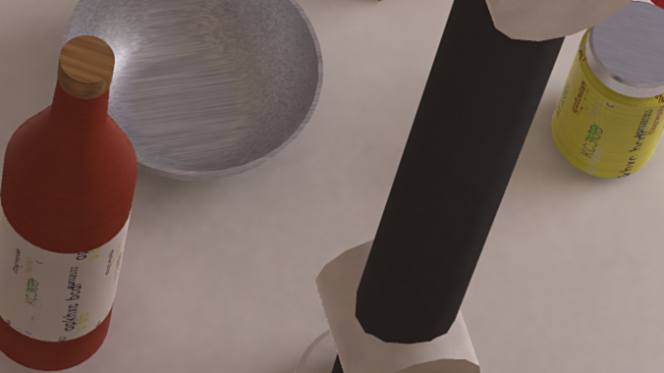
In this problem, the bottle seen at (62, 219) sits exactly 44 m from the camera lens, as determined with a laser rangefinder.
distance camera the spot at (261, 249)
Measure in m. I'd say 2.24 m.
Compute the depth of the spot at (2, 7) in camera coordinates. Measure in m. The depth is 2.3 m.
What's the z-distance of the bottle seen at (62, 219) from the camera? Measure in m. That 44 m doesn't fit this picture. I'd estimate 2.02 m.
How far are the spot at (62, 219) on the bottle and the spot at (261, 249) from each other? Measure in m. They're about 0.25 m apart.
